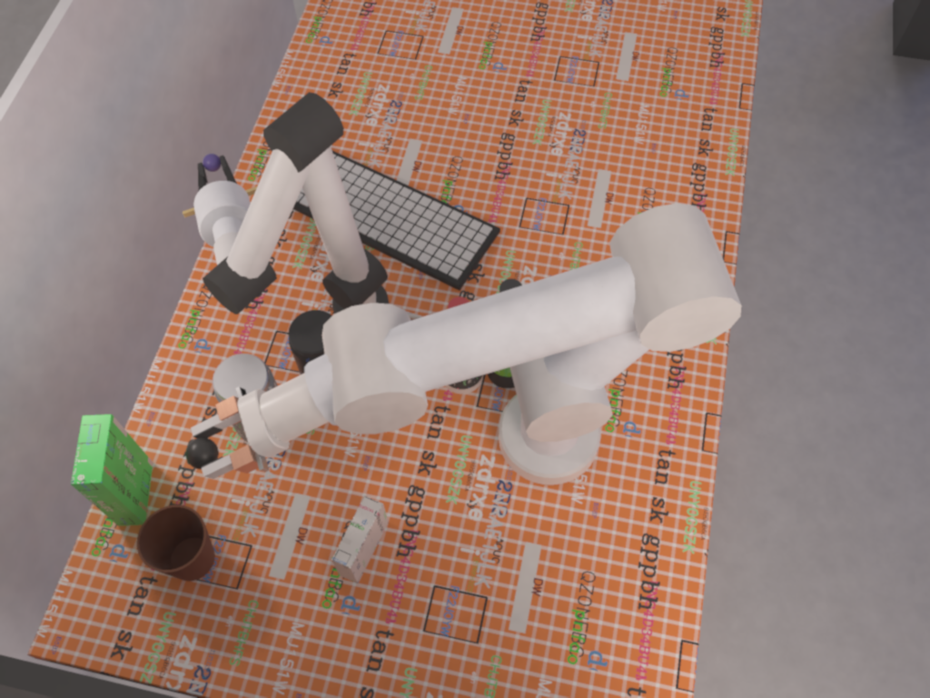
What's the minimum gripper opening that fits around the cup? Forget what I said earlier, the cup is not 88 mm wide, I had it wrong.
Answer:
About 98 mm.
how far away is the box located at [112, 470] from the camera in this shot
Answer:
About 1164 mm.
